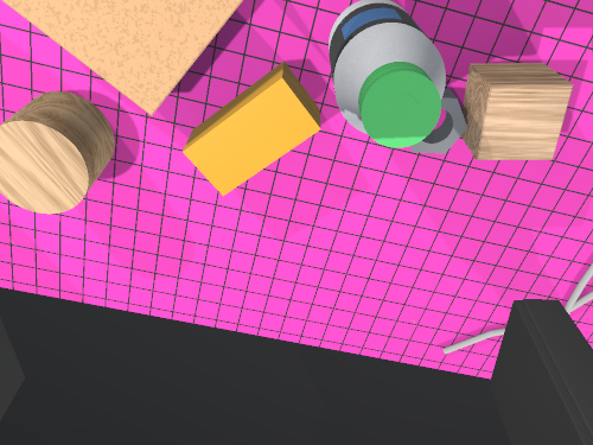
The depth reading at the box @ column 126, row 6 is 24 cm.
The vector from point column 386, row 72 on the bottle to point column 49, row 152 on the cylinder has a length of 18 cm.
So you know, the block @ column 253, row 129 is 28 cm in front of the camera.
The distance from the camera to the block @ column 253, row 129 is 28 cm.
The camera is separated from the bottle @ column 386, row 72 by 20 cm.
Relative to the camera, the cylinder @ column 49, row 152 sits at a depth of 27 cm.
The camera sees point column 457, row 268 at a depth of 36 cm.
